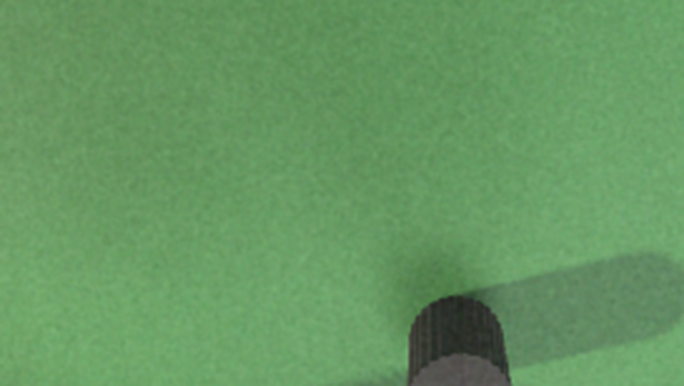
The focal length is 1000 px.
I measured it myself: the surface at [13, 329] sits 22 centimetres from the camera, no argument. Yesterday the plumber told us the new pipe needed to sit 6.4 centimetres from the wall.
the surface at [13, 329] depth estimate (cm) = 22
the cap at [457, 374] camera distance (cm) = 18.7
